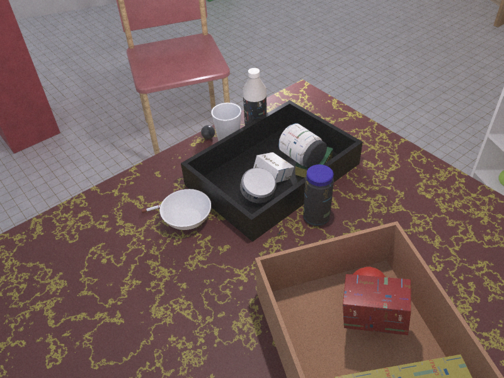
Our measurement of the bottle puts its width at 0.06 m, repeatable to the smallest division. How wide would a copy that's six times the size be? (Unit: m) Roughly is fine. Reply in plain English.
That would be 0.36 m.
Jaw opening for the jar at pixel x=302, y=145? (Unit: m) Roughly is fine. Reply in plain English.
0.08 m wide.
